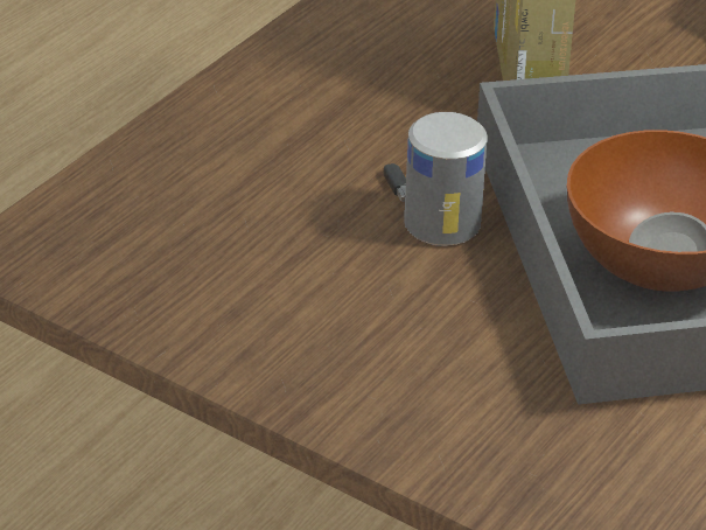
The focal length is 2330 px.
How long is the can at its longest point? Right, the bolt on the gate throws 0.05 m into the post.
0.13 m.
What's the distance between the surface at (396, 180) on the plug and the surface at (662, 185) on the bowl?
0.26 m.
